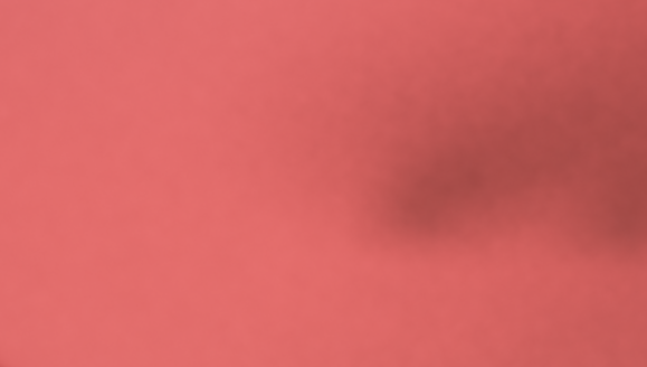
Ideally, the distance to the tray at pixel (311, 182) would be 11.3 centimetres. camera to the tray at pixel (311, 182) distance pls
14.5 centimetres
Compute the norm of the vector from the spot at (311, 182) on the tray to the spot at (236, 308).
5.3 centimetres
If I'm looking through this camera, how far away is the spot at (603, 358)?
20 centimetres
